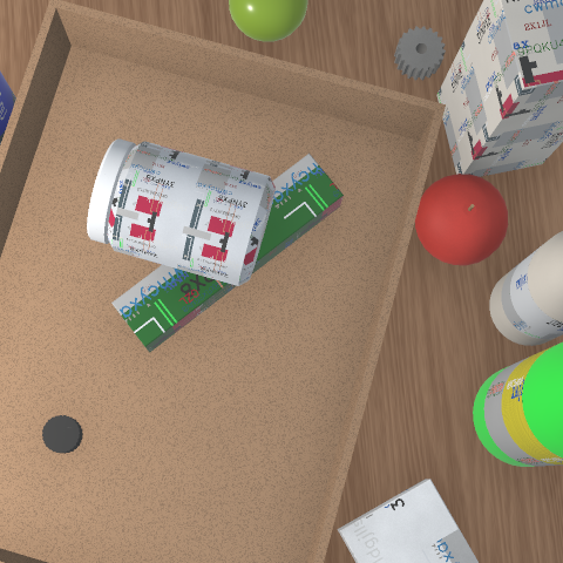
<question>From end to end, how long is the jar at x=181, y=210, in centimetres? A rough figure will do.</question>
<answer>12 centimetres</answer>
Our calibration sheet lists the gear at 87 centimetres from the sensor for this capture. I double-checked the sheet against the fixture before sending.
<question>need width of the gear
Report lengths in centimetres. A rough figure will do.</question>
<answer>4 centimetres</answer>
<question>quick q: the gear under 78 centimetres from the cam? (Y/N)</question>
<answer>N</answer>
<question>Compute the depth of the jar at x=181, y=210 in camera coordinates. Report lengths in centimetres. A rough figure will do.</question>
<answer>74 centimetres</answer>
